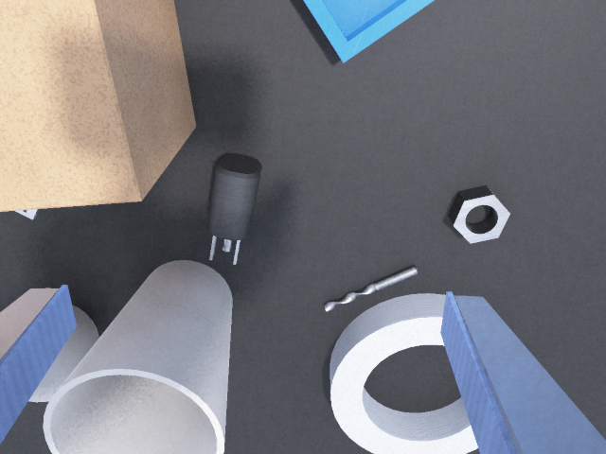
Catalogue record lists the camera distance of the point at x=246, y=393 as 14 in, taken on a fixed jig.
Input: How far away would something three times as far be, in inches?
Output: Going by the figure you gave, it's 42 in.
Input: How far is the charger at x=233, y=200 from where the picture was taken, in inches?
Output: 10.3 in.
